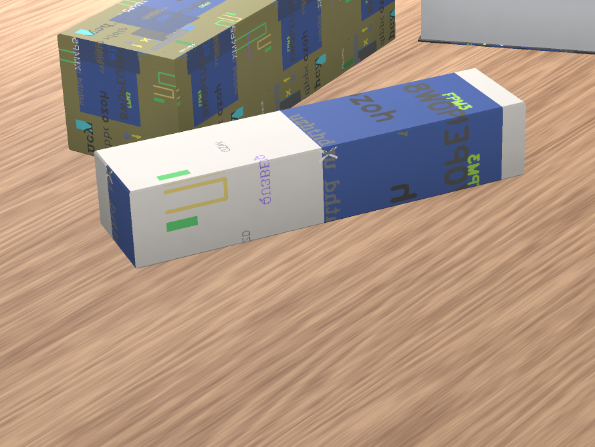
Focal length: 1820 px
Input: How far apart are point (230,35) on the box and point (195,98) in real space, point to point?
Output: roughly 0.037 m
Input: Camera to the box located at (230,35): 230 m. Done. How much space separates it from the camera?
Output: 230 m can't be right. It looks like about 0.863 m.
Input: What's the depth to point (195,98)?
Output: It's roughly 0.851 m from the lens.
